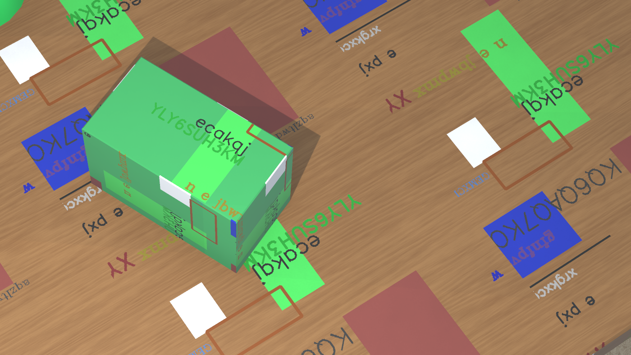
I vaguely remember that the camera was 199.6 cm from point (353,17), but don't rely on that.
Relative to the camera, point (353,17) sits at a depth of 118.5 cm.
